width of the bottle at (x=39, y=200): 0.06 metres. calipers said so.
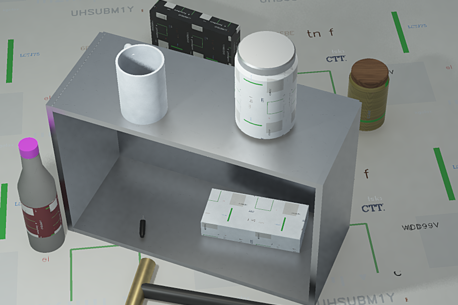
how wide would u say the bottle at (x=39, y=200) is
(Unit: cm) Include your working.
Actual span ≈ 6.0 cm (as stated)
So the width is 6.0 cm.
